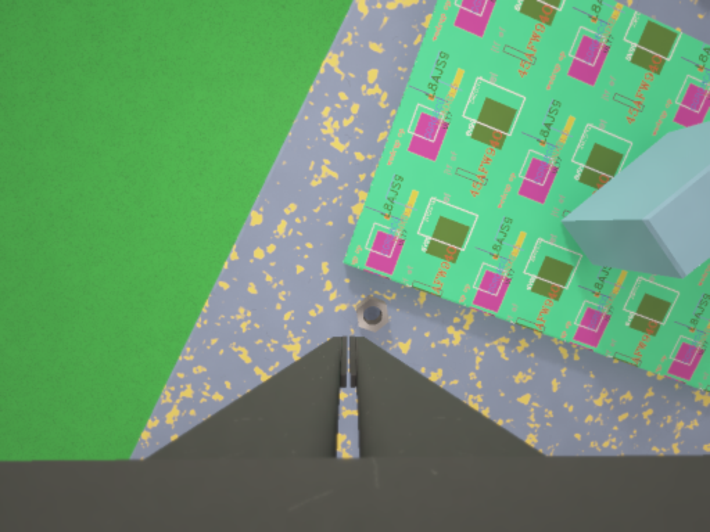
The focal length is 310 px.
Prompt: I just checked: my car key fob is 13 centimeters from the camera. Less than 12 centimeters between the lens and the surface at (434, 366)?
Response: no

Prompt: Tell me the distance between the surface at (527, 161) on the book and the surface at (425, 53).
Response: Around 7 centimeters, point to point.

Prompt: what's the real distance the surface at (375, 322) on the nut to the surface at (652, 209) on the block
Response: Roughly 12 centimeters.

